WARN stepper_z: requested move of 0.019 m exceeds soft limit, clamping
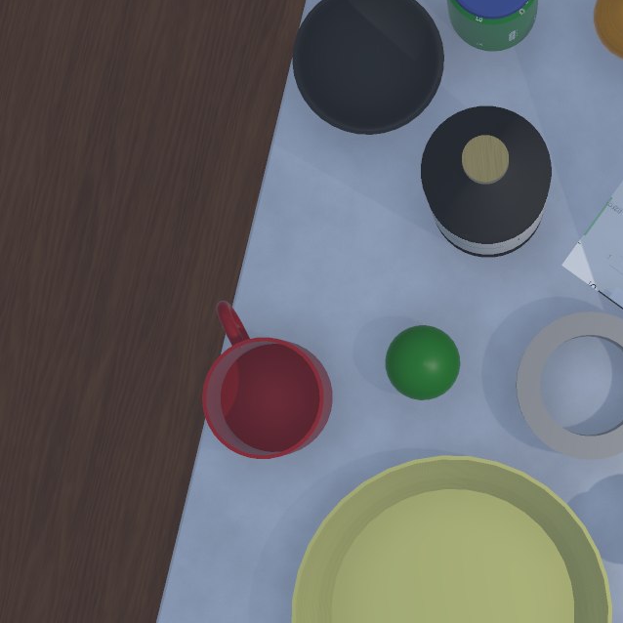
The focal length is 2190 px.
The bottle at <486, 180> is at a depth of 1.39 m.
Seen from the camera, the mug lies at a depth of 1.68 m.
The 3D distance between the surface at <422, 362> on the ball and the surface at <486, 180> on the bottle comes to 0.28 m.
